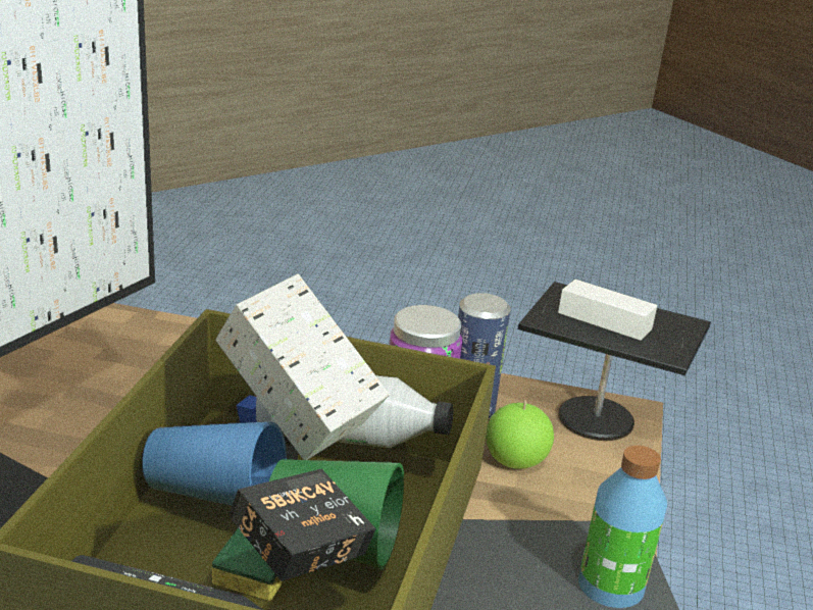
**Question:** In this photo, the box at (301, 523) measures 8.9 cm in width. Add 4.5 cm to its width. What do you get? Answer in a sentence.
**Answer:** That would be 13.4 cm.

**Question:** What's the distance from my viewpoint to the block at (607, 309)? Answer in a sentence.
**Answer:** The camera sees the block at (607, 309) at a depth of 111.1 cm.

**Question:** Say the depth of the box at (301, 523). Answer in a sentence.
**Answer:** The z-distance from the camera to the box at (301, 523) is 83.1 cm.

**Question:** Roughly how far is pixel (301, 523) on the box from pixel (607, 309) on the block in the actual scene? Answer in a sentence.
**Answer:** A string stretched from pixel (301, 523) on the box to pixel (607, 309) on the block would measure 44.6 cm.

